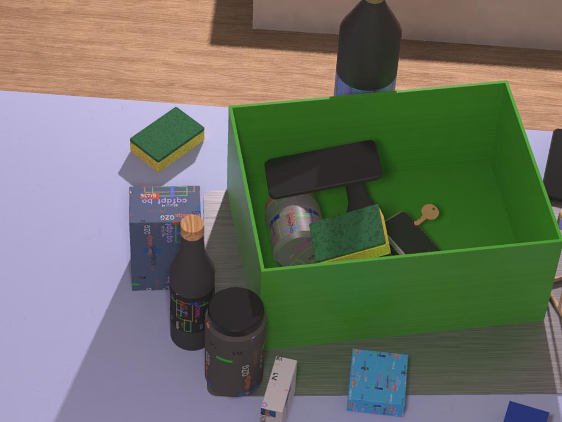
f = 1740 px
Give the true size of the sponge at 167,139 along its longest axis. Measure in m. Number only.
0.1
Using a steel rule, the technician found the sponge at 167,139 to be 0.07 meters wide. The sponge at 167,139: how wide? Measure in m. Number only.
0.07
